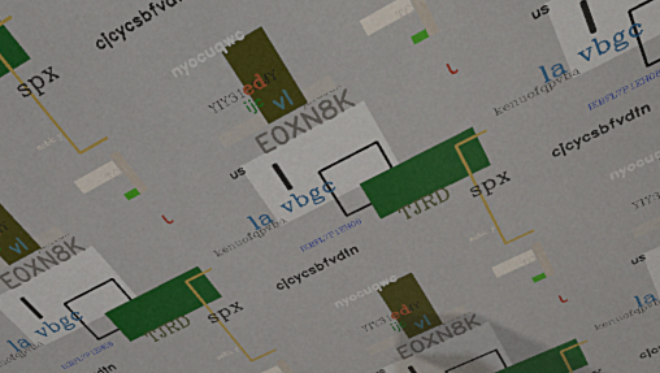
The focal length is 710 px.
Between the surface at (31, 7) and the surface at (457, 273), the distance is 10.2 centimetres.
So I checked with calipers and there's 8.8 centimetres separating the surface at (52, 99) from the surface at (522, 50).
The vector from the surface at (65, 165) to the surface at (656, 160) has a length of 11.9 centimetres.
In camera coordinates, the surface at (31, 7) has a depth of 12 centimetres.
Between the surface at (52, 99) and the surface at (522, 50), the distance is 8.8 centimetres.
